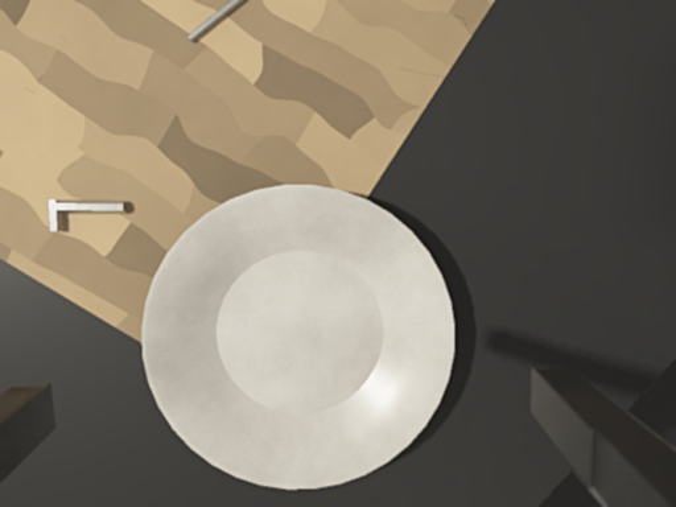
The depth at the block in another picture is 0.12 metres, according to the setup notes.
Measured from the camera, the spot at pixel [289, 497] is 0.335 metres away.
